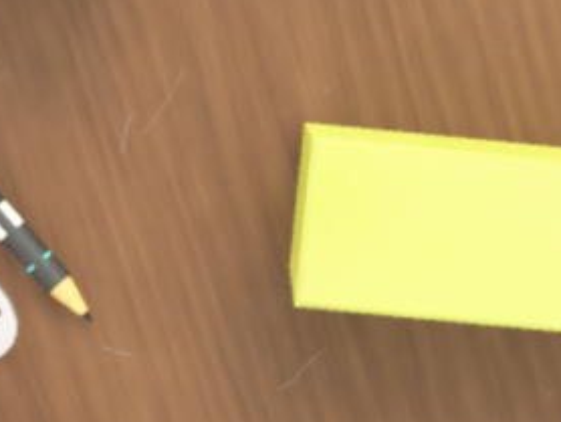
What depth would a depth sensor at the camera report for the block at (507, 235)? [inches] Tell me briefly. Depth: 8 inches.
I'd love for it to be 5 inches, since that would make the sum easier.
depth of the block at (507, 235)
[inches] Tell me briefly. Approximately 8 inches.
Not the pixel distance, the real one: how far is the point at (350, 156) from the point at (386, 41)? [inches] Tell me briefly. It's about 2 inches.
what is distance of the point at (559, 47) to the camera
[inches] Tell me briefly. 10 inches.
